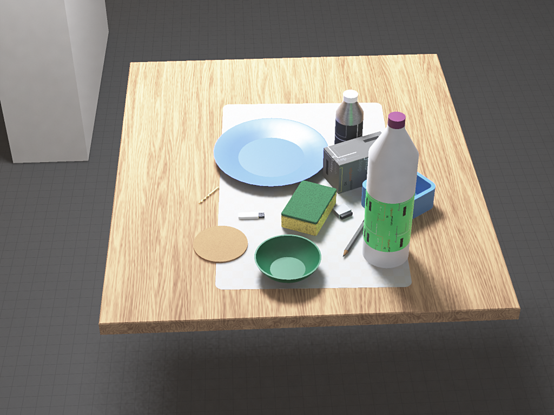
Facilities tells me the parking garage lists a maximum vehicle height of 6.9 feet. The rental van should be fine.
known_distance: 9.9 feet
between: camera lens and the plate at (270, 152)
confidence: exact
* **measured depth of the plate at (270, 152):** 9.9 feet
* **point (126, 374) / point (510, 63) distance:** 9.1 feet
